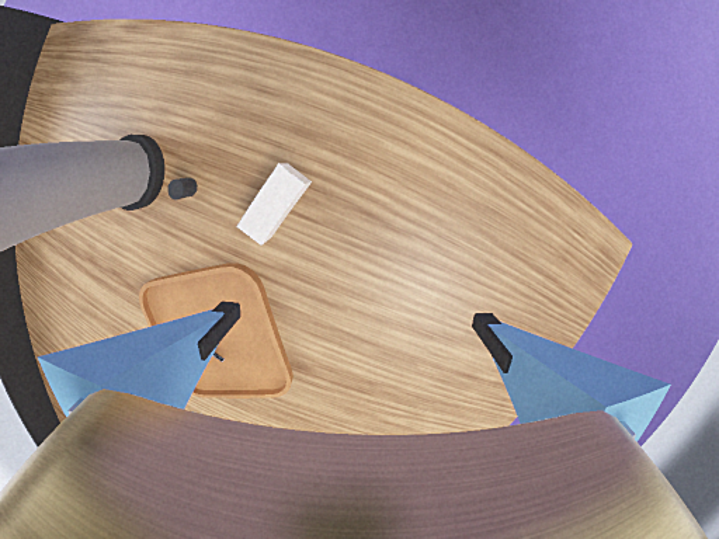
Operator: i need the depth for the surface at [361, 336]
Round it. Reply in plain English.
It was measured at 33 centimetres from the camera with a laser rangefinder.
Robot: Based on your figure, 33 centimetres.
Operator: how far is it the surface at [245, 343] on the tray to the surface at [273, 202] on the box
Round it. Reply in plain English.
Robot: Straight line: 18 centimetres.
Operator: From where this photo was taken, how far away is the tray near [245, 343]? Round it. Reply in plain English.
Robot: The camera is 33 centimetres from the tray near [245, 343].
